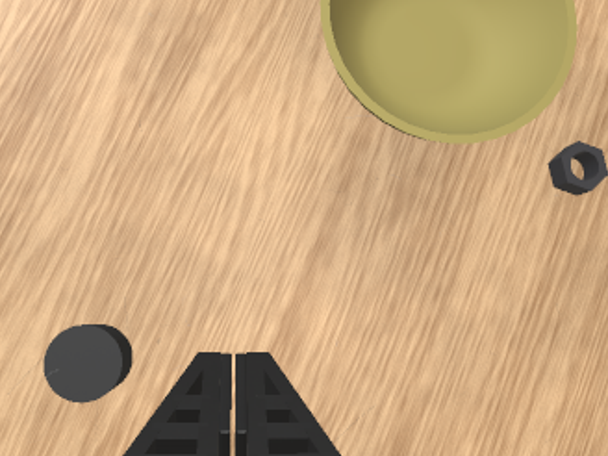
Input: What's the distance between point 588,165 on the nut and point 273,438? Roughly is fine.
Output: About 18 cm.
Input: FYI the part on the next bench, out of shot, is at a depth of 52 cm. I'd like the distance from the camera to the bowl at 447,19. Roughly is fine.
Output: Looks like 22 cm.
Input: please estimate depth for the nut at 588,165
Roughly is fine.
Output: Maybe 22 cm.
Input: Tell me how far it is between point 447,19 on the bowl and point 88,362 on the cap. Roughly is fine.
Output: About 17 cm.
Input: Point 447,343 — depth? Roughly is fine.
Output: About 20 cm from the camera.
